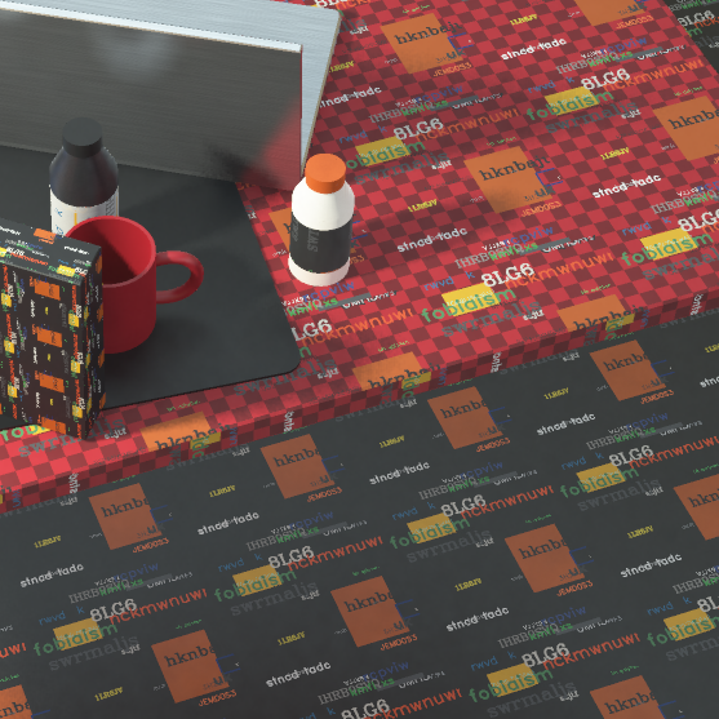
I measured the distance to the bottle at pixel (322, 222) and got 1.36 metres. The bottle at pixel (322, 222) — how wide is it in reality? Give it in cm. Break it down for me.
Depth = 136.0 cm (your figure)
Endpoints: (291, 217), (351, 221)
Span in the image = √((351 - 291)² + (221 - 217)²) = 60 px
Focal length ≈ 2490 px
Physical span = depth × span in the image / focal length = 136.0 × 60 / 2490 = 3.3 cm
